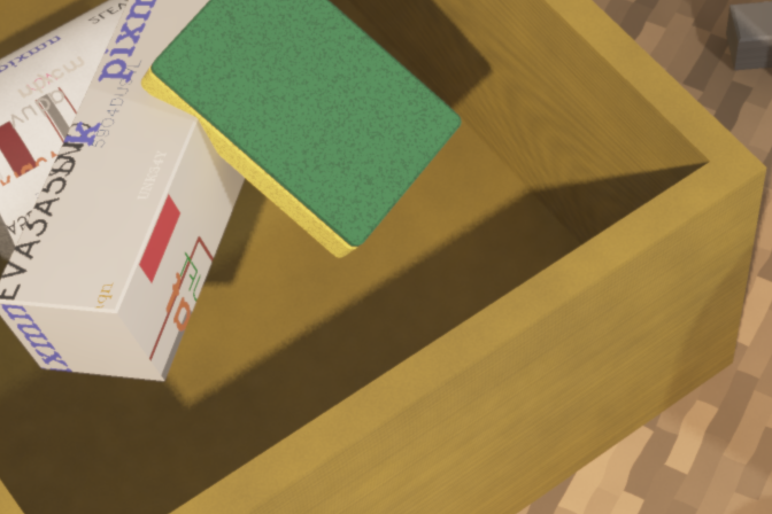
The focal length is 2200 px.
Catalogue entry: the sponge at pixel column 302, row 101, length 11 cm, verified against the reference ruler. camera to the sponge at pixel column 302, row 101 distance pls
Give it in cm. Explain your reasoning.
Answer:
Real size = 11.0 cm, as given
Edge pixels: (199, 12), (405, 192)
Apparent size = √((405 - 199)² + (192 - 12)²) = 274 px
Depth = focal length × real size / apparent size = 2200 × 11.0 / 274 = 88.3 cm
